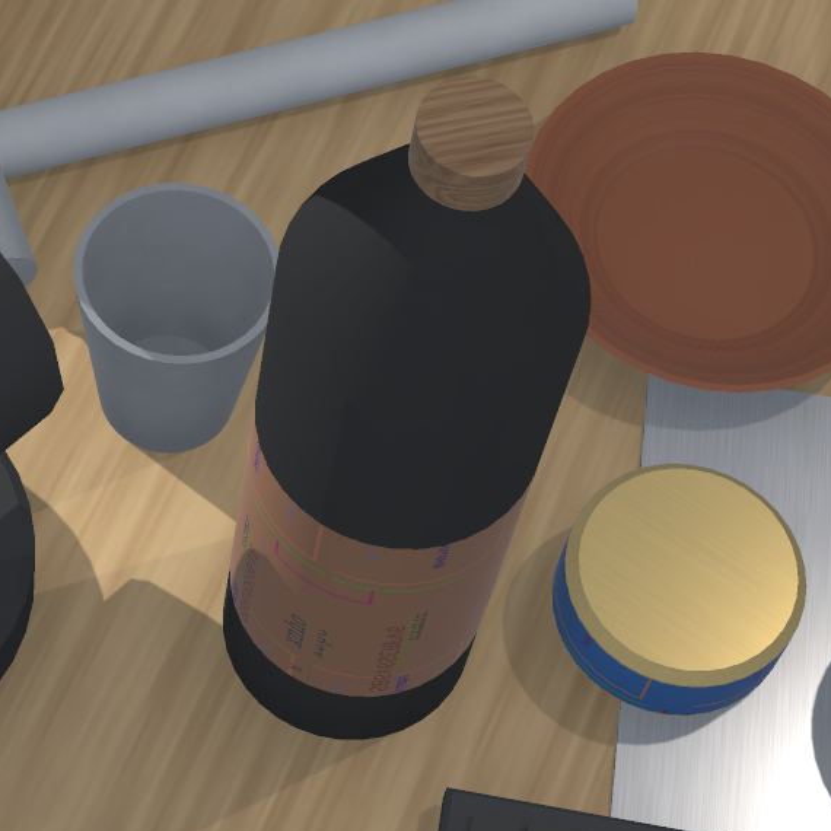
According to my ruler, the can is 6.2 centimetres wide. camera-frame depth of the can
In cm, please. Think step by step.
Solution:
Real size: about 6.2 cm (from the question)
Edge pixels: (571, 531), (784, 647)
Apparent size = sqrt((784 - 571)^2 + (647 - 531)^2) = 243 px
Focal length: about 2770 px
Distance = focal length * real size / apparent size = 2770 * 6.2 / 243 = 70.7 cm
